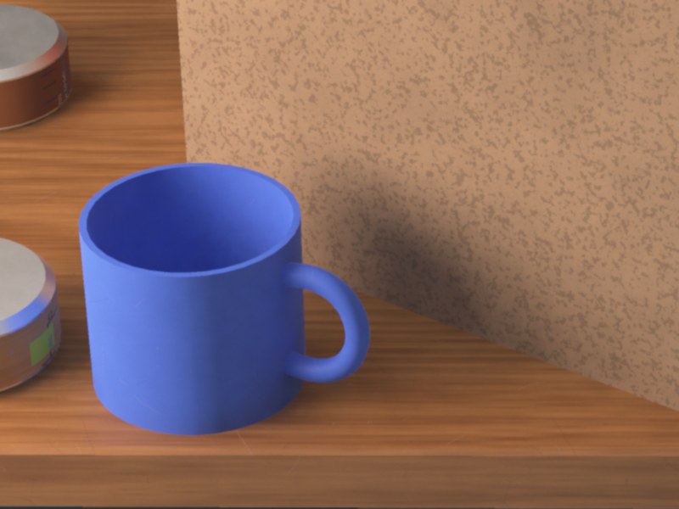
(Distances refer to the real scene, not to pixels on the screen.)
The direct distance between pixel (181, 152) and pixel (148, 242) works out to 16 cm.
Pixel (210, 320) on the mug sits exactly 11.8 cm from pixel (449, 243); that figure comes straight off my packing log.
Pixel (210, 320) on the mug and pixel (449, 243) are 11.8 cm apart.
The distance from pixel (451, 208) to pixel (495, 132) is 4.5 cm.
